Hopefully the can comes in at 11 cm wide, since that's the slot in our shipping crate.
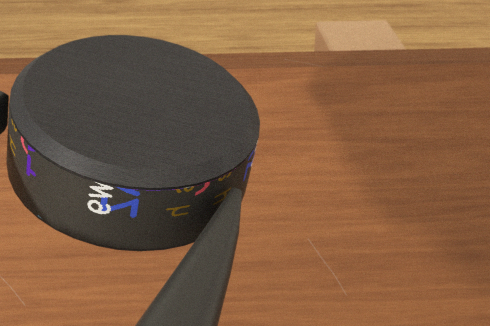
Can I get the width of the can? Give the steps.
Distance from the camera: about 31.7 cm
Opposite edges: (7, 132), (254, 154)
Size in the image = sqrt((254 - 7)^2 + (154 - 132)^2) = 248 px
Focal length: about 970 px
Actual size = distance from the camera * size in the image / focal length = 31.7 * 248 / 970 = 8.1 cm
